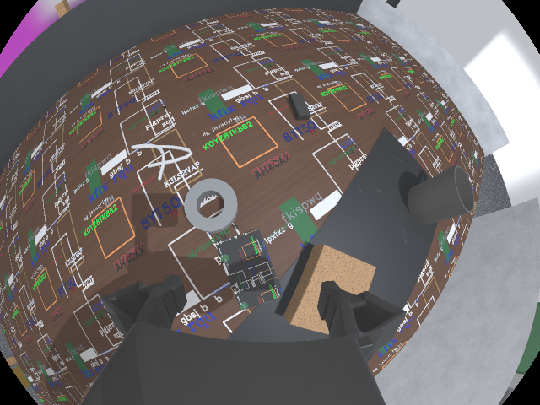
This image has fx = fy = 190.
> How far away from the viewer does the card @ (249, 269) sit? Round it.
The card @ (249, 269) sits about 21 centimetres away.
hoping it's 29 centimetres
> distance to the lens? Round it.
Approximately 21 centimetres.
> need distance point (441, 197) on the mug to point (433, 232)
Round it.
roughly 11 centimetres
